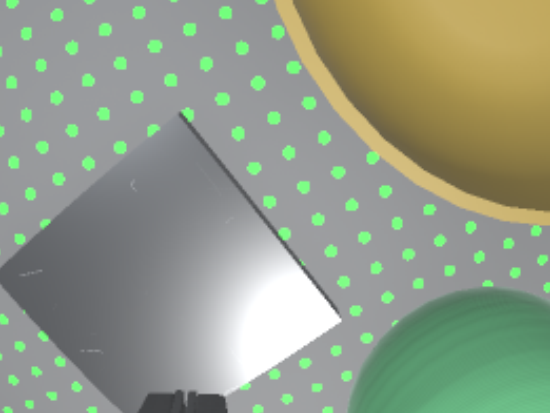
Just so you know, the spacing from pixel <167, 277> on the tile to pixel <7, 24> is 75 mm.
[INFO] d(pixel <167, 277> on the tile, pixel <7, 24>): 75 mm.
